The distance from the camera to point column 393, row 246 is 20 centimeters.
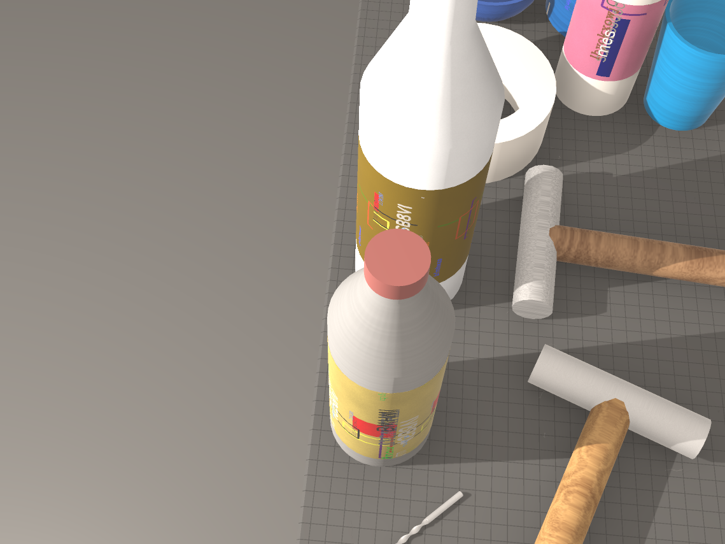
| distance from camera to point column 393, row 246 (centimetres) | 20 |
